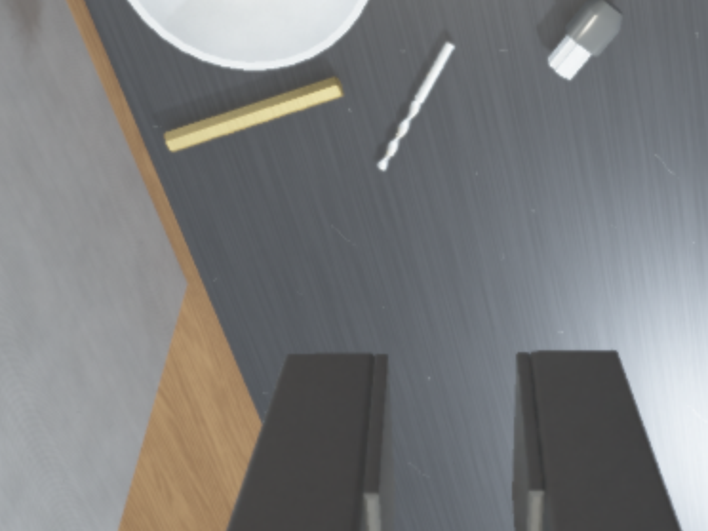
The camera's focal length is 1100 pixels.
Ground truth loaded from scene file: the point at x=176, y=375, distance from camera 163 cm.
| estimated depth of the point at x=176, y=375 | 163 cm. |
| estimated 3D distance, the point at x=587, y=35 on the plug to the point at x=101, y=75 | 102 cm. |
